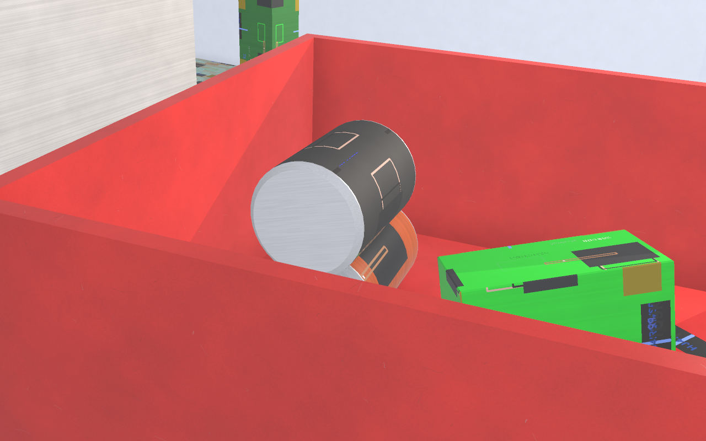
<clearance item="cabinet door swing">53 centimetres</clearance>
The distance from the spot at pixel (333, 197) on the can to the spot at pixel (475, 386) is 18.7 centimetres.
